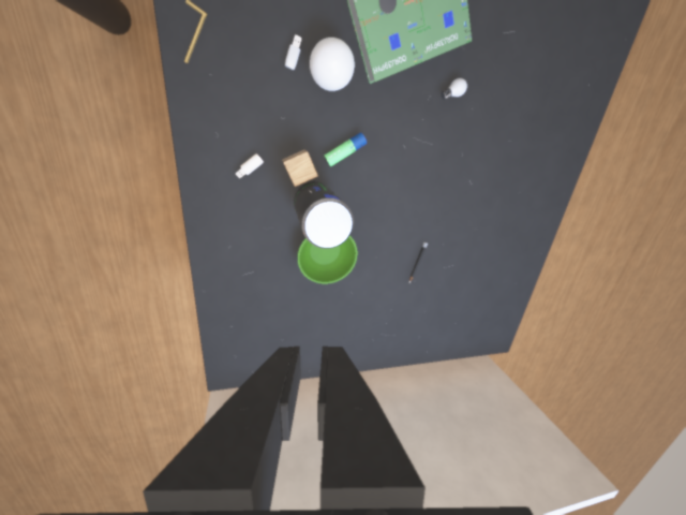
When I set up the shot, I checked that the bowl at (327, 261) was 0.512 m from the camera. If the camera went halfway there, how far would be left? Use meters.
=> 0.256 m
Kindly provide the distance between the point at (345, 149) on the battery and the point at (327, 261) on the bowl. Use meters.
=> About 0.189 m
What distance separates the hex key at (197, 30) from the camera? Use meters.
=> About 0.343 m
